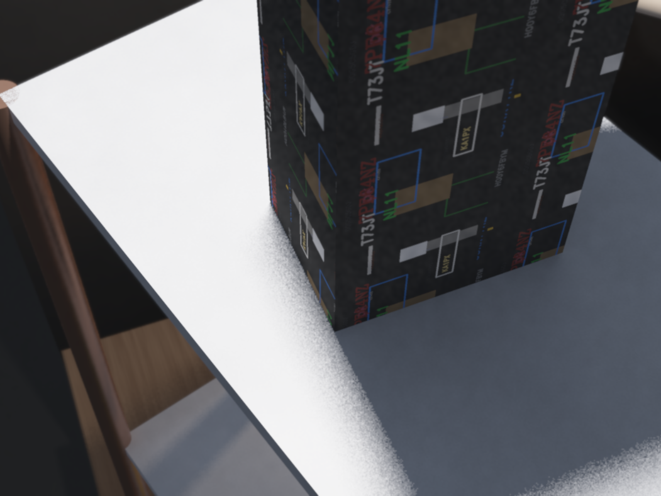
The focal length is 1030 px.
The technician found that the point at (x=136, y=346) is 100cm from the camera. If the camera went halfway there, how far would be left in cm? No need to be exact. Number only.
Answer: 50
